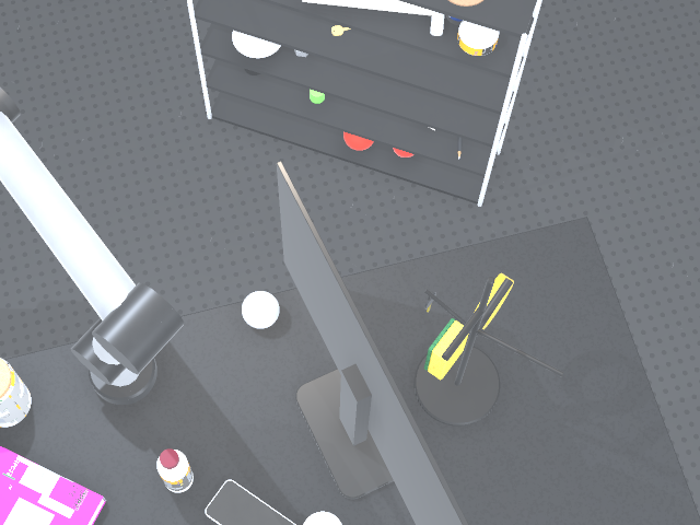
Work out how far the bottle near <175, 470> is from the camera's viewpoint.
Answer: Approx. 202 centimeters
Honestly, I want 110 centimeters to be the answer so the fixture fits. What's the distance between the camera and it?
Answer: Approx. 202 centimeters
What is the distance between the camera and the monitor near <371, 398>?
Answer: Approx. 193 centimeters
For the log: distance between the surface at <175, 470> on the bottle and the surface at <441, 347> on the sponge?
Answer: Approx. 50 centimeters
